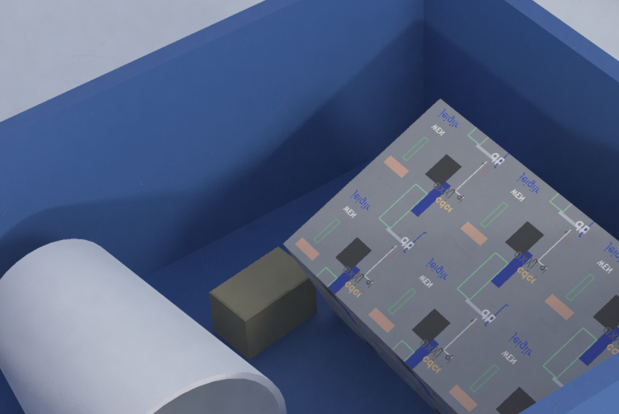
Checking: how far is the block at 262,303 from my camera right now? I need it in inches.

30.1 inches.

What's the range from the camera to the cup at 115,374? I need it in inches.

25.9 inches.

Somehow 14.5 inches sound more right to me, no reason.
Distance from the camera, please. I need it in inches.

25.9 inches.

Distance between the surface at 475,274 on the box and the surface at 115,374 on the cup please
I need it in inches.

6 inches.

